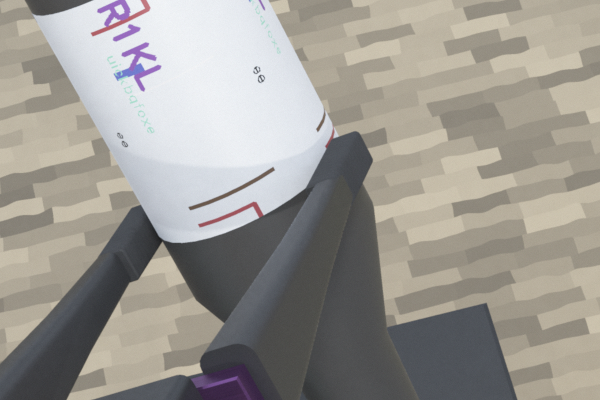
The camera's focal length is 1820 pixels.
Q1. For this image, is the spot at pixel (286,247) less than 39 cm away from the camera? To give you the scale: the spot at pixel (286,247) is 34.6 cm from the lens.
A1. yes

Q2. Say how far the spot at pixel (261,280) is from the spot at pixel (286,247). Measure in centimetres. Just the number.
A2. 1.4

